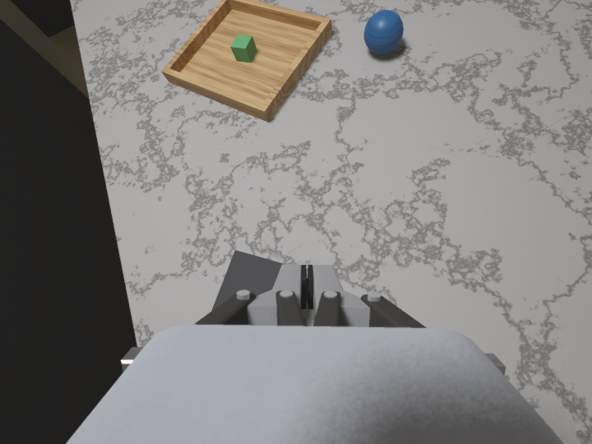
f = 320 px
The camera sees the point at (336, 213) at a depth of 26 cm.
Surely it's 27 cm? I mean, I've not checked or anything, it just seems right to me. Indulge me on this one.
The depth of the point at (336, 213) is 26 cm.
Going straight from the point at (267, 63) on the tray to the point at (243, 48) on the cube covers 3 cm.
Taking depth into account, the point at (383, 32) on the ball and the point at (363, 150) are 11 cm apart.
